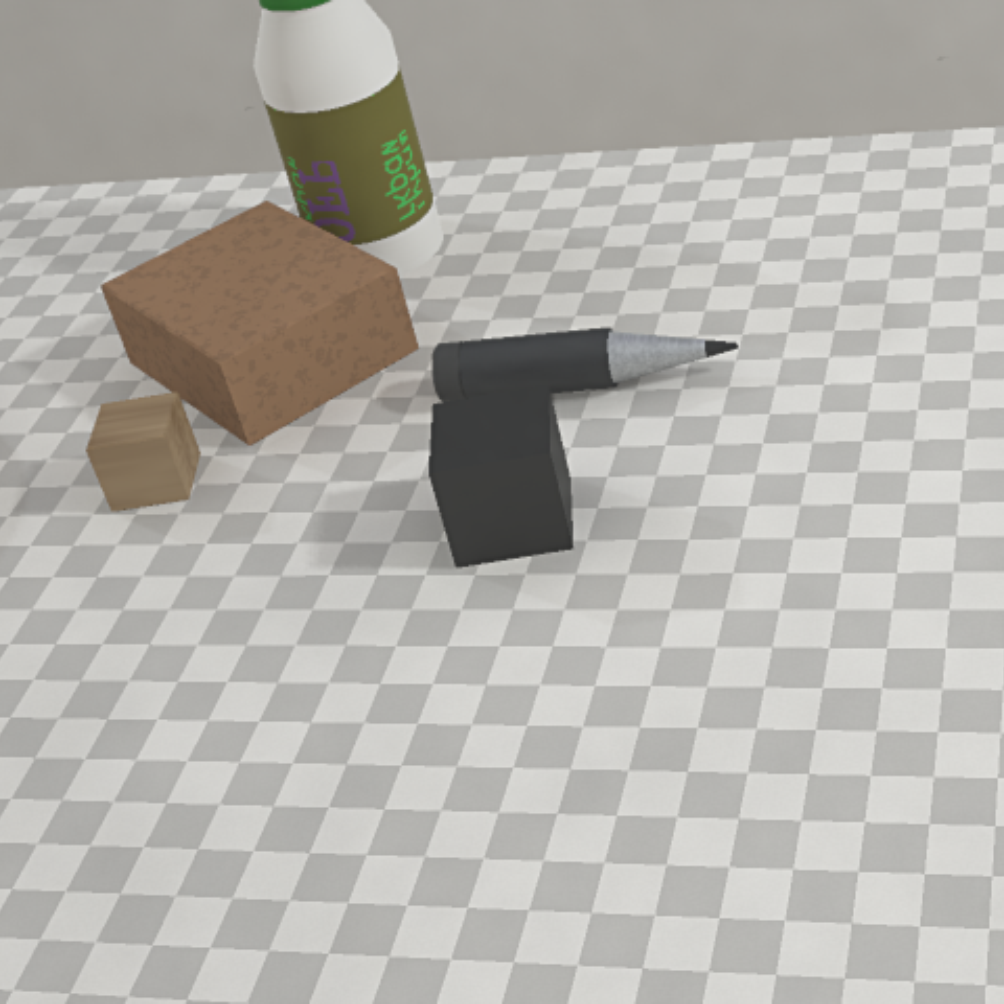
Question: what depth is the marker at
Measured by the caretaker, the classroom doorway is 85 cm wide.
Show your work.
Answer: Physical span ~ 1.7 cm
Opposite edges: (582, 331), (587, 389)
Span in pixels = sqrt((587 - 582)**2 + (389 - 331)**2) = 58 px
Focal length ~ 1910 px
Distance from the camera = focal length * physical span / span in pixels = 1910 * 1.7 / 58 = 56.0 cm
